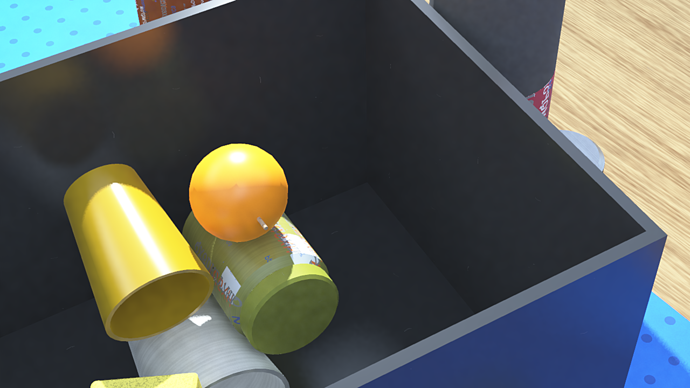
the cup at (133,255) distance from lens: 651 millimetres
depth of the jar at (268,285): 673 millimetres
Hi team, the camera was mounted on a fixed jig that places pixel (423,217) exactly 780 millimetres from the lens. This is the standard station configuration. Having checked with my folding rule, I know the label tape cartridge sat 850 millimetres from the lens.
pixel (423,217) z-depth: 780 millimetres
